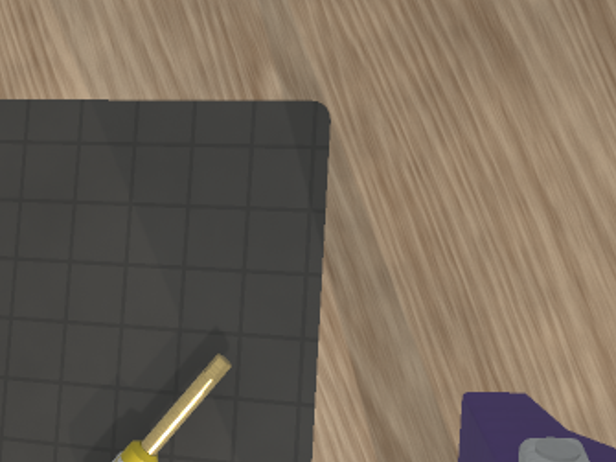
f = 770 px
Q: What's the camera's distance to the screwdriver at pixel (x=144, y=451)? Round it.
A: roughly 0.35 meters
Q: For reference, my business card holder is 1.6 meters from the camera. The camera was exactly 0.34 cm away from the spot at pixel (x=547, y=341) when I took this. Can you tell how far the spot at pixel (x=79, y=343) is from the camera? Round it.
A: roughly 0.37 meters
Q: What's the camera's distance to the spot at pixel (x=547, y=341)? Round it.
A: 0.34 cm can't be right. It looks like about 0.34 meters.
